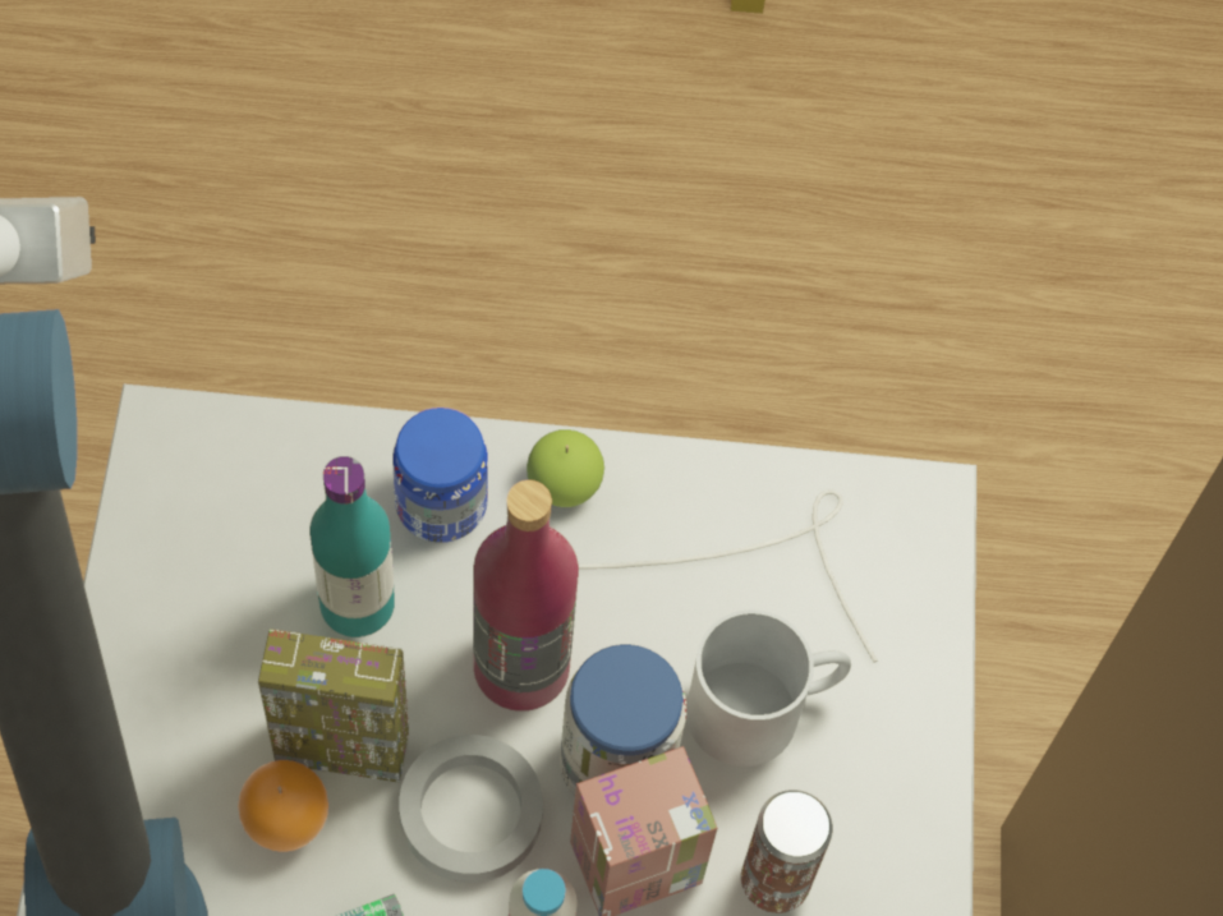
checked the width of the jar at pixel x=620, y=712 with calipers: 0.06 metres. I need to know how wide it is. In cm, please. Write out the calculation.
True size = 6.0 cm (as stated)
No estimate is needed, so the answer is 6.0 cm.
